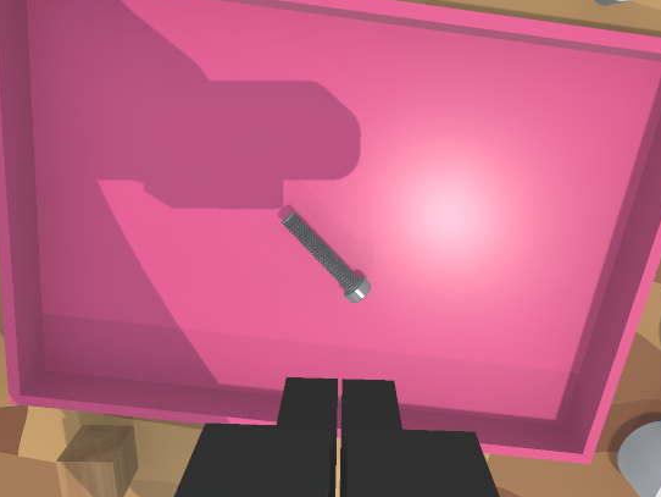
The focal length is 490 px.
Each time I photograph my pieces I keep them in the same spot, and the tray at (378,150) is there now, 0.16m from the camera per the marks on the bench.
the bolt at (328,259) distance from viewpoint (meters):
0.164
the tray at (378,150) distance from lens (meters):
0.16
